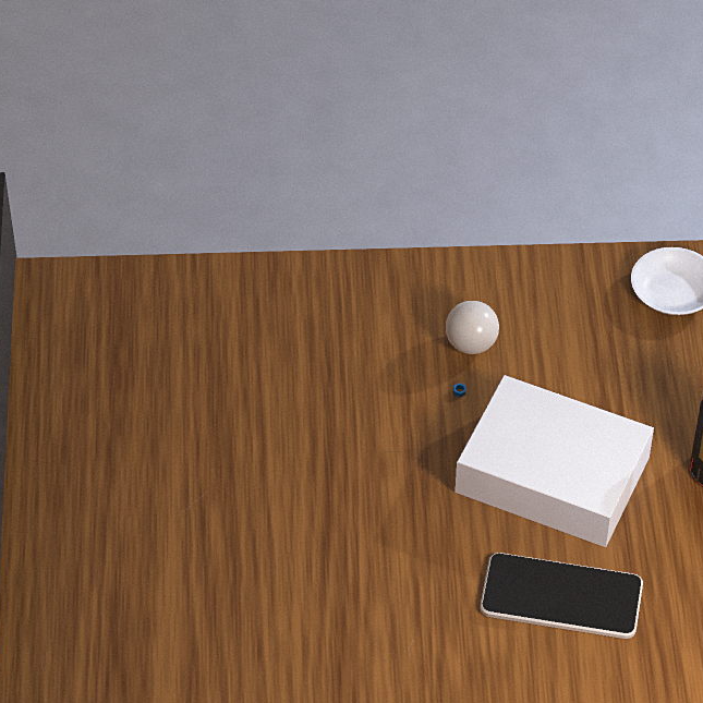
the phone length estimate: 0.15m
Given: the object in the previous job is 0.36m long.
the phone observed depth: 2.6m
